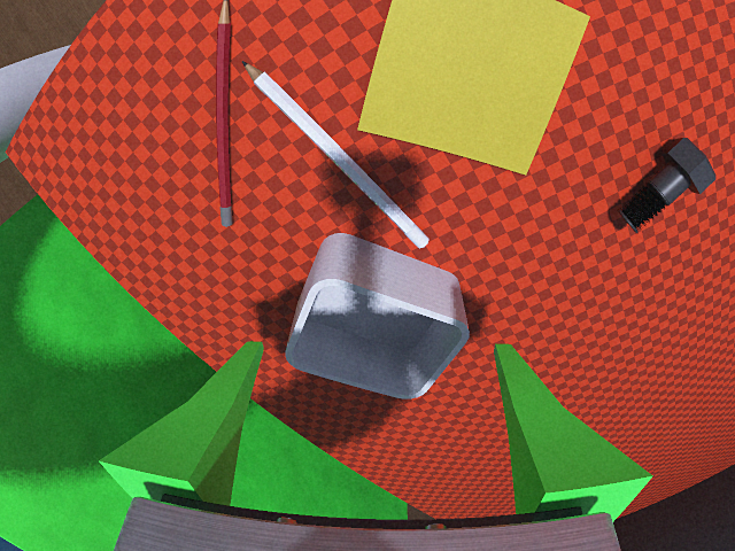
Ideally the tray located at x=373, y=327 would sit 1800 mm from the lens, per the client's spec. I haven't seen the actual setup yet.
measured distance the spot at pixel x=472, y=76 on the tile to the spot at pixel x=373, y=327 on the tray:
176 mm
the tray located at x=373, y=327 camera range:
289 mm
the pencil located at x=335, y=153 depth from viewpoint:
210 mm
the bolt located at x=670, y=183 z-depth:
188 mm
